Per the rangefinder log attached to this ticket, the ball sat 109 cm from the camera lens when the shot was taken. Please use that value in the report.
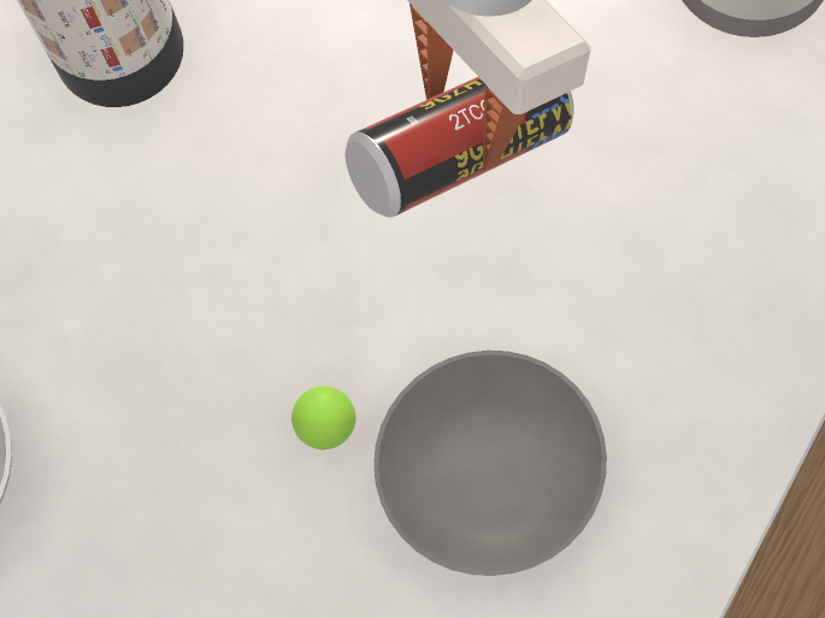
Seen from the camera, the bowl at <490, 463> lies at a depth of 111.8 cm.
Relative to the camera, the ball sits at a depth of 109 cm.
